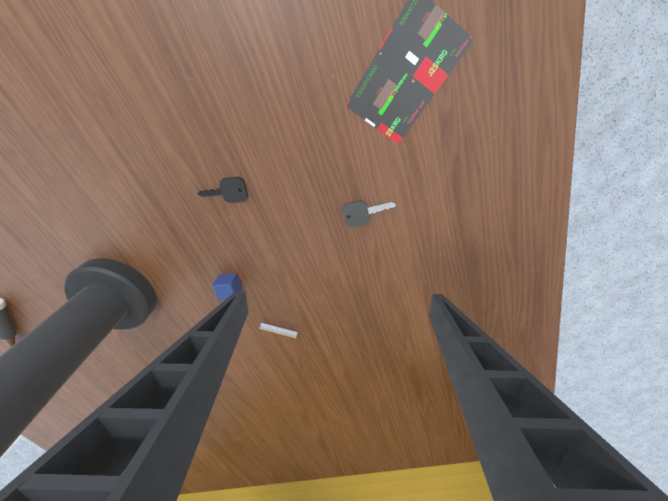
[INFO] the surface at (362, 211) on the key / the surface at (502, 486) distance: 9 inches
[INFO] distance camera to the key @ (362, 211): 11 inches
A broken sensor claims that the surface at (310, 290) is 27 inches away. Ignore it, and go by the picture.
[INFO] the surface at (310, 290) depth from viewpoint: 13 inches
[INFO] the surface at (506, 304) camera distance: 13 inches
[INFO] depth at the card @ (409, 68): 9 inches
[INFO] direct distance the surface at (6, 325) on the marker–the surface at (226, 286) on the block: 12 inches
